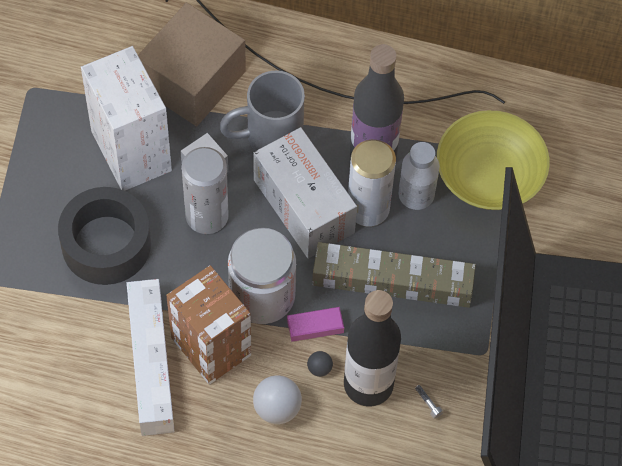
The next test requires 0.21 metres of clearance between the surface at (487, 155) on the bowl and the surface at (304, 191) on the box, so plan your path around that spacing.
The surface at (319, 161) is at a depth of 2.33 metres.
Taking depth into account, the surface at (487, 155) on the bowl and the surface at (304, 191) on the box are 0.26 metres apart.
